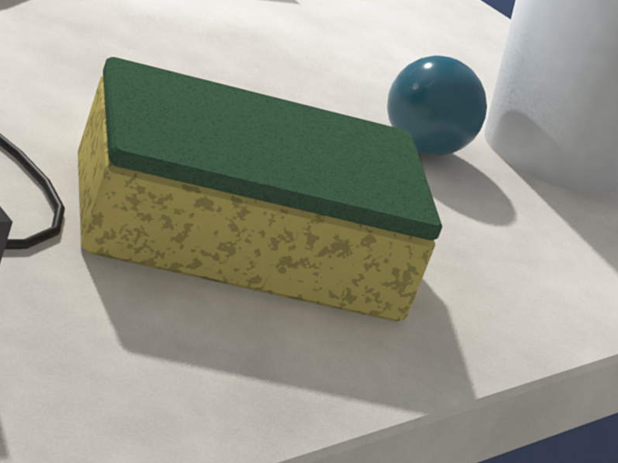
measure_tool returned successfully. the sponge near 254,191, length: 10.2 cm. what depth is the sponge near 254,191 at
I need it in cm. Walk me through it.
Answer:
Real size ≈ 10.2 cm (from the question)
Edge pixels: (78, 149), (436, 238)
Size in the image = √((436 − 78)² + (238 − 149)²) = 369 px
Focal length ≈ 2180 px
Depth = focal length × real size ÷ size in the image = 2180 × 10.2 ÷ 369 = 60.3 cm
